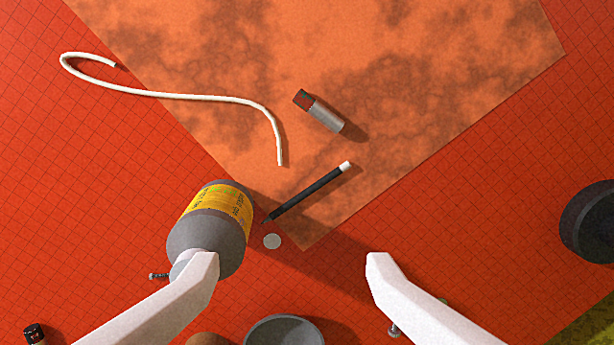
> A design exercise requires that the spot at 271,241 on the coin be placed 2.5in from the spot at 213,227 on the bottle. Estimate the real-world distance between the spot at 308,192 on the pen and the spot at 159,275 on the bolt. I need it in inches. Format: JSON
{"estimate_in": 7}
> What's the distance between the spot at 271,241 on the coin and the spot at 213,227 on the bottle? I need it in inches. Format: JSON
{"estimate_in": 4.5}
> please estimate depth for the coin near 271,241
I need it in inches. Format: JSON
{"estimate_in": 13.4}
